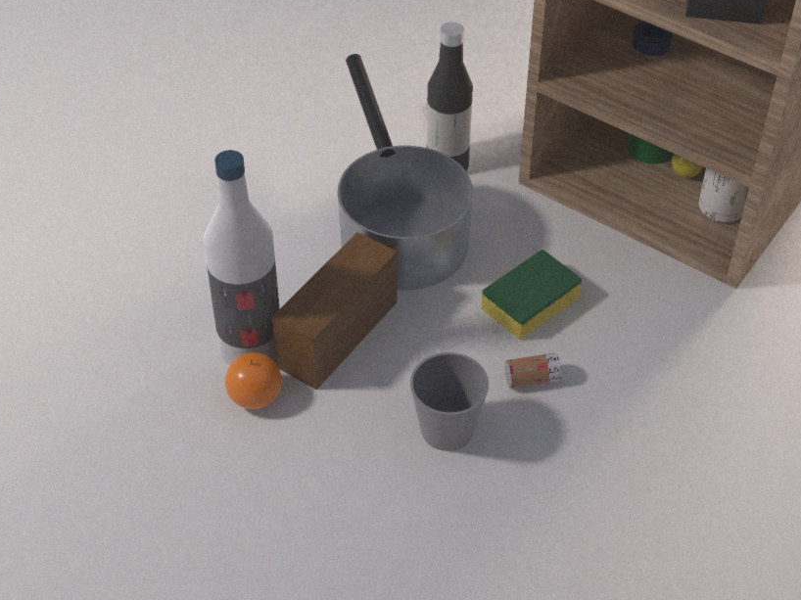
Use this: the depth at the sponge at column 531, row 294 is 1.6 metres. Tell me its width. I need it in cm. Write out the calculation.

Distance ~ 160.0 cm (your figure)
Opposite edges: (513, 268), (549, 318)
Size in pixels = sqrt((549 - 513)**2 + (318 - 268)**2) = 62 px
Focal length ~ 1330 px
Real size = distance * size in pixels / focal length = 160.0 * 62 / 1330 = 7.5 cm
